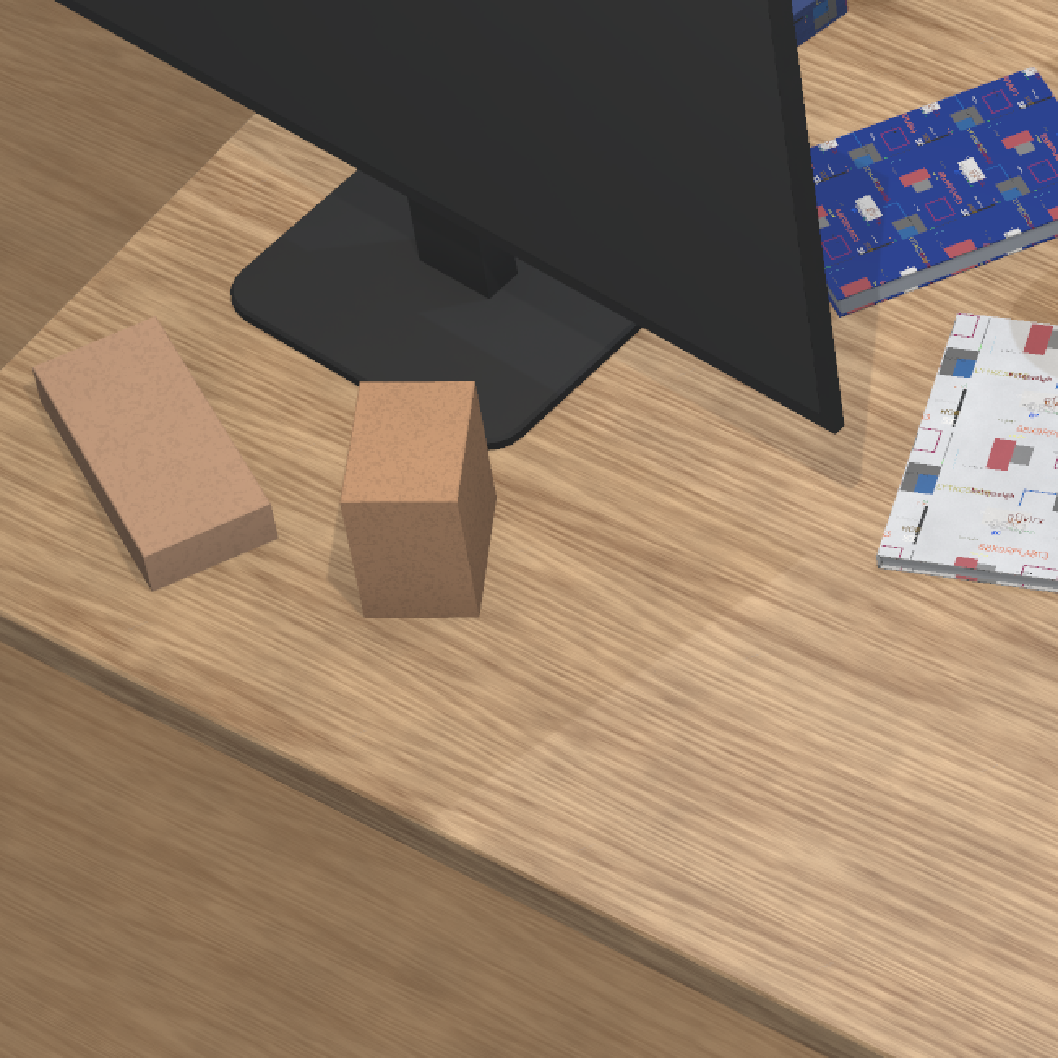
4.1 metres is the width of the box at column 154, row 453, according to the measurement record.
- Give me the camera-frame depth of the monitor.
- 3.53 metres
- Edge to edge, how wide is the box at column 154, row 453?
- That 4.1 metres doesn't fit this picture. I'd estimate 0.08 metres.
